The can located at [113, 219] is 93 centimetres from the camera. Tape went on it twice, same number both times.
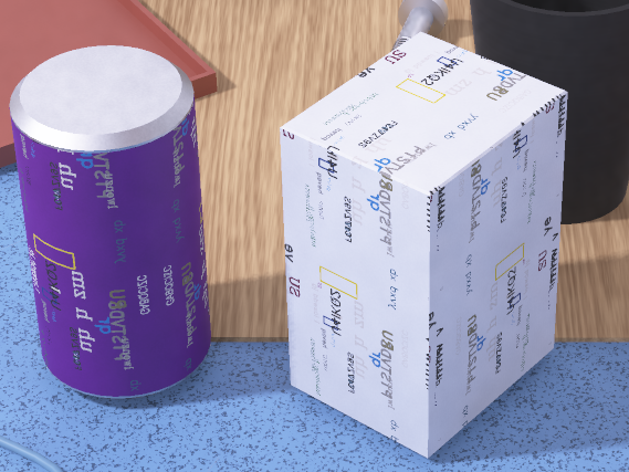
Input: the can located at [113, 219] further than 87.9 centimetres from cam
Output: yes
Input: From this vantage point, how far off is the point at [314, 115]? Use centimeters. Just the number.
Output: 92
